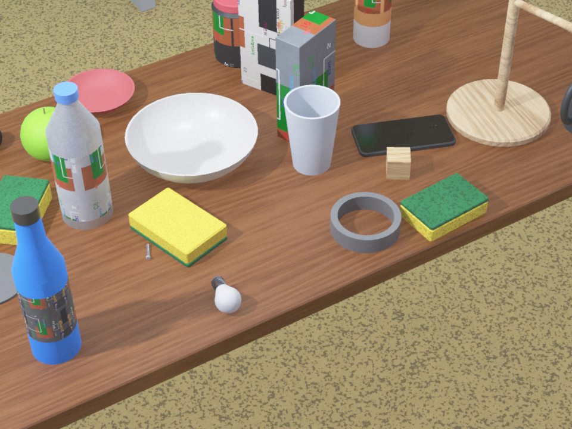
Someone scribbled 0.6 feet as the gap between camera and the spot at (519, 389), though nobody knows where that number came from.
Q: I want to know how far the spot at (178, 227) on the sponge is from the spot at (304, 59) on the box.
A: approx. 1 foot
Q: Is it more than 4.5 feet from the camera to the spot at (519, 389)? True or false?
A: true
